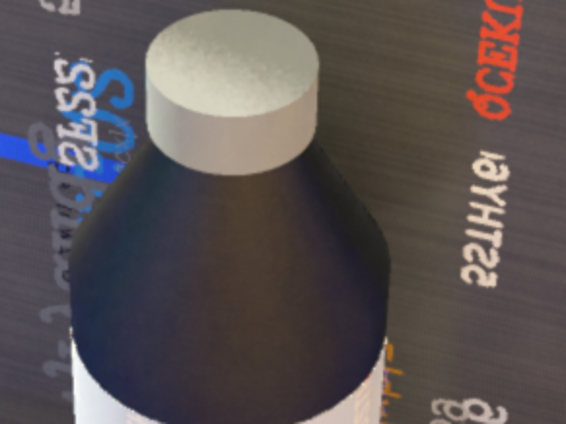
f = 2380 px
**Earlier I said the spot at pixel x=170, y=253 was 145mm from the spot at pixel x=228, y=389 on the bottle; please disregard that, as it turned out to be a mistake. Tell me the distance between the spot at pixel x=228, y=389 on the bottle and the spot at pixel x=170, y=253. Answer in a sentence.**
The distance from the spot at pixel x=228, y=389 on the bottle to the spot at pixel x=170, y=253 is 27mm.

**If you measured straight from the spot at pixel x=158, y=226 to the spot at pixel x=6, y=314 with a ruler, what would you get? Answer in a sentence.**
The segment joining the spot at pixel x=158, y=226 and the spot at pixel x=6, y=314 has a length of 112mm.

